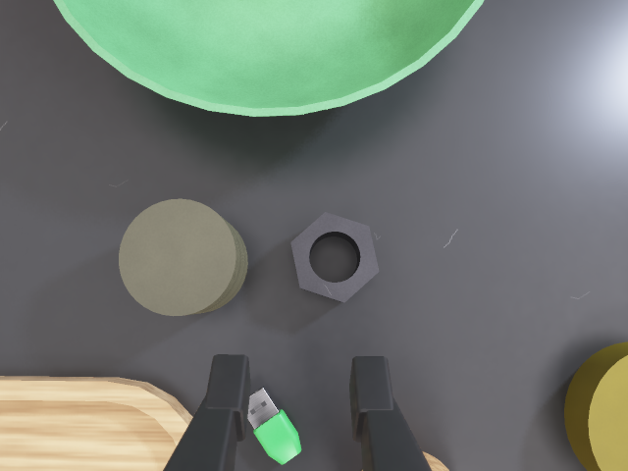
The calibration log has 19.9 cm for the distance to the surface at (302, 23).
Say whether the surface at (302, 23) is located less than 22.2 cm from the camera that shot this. yes
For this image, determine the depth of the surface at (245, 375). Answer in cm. 10.4
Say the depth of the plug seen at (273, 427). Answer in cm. 17.8
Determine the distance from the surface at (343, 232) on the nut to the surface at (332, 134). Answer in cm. 4.2
